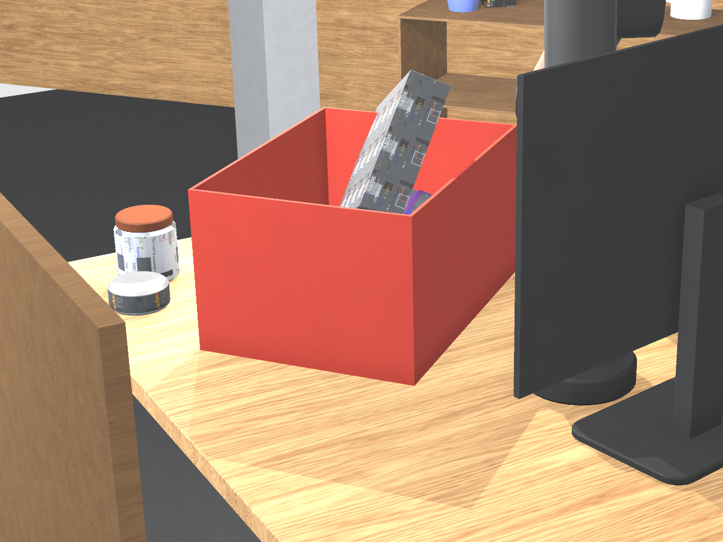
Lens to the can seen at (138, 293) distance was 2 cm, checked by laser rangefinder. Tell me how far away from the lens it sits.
I think there's been a mix-up: it looks like 2 meters, not 2 cm.
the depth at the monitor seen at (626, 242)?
~1.5 meters
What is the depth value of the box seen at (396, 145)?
~1.88 meters
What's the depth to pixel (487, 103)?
~3.2 meters
